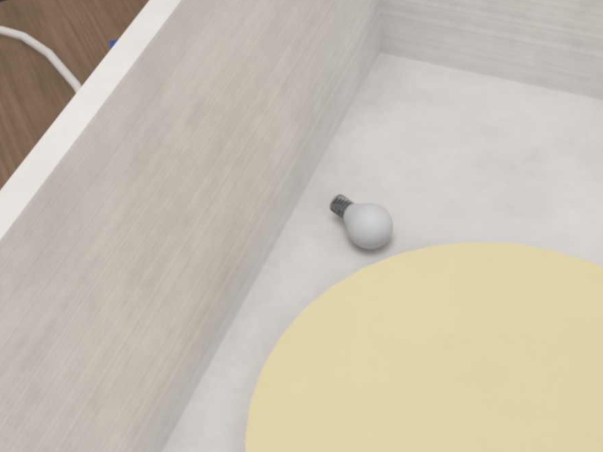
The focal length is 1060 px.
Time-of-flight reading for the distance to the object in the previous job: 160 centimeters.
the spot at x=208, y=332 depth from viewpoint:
55.8 centimeters.
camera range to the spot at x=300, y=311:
59.3 centimeters.
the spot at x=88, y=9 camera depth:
79.3 centimeters.
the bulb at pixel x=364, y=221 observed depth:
60.2 centimeters.
